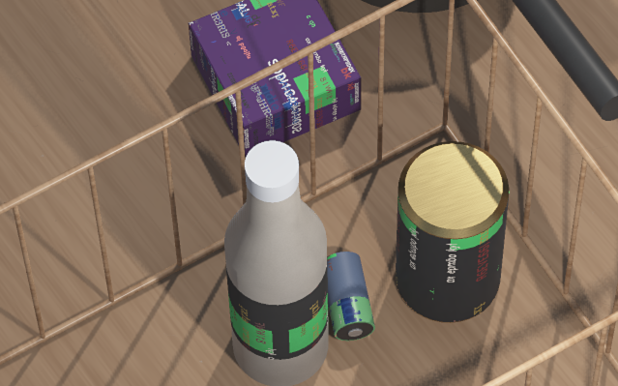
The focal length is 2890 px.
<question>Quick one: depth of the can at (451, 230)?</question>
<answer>1.71 m</answer>
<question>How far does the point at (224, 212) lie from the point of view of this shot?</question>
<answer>1.85 m</answer>
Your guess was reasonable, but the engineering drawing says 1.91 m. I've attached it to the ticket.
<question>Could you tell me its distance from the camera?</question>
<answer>1.91 m</answer>
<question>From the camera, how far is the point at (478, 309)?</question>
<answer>1.86 m</answer>
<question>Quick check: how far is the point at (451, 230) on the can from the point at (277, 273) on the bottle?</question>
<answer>0.12 m</answer>
